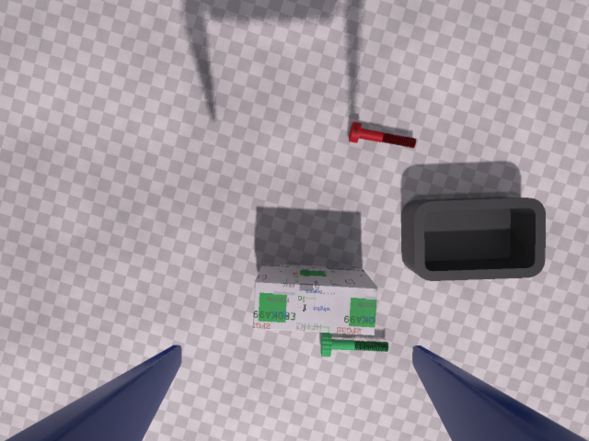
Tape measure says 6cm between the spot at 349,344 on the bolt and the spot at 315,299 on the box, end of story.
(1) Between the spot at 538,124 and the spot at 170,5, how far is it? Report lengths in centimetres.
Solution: 23.9cm
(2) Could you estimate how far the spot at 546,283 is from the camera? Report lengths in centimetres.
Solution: 25.4cm
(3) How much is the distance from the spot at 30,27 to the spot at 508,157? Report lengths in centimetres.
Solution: 30.7cm
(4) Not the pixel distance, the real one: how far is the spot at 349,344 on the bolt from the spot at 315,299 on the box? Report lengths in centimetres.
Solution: 6cm
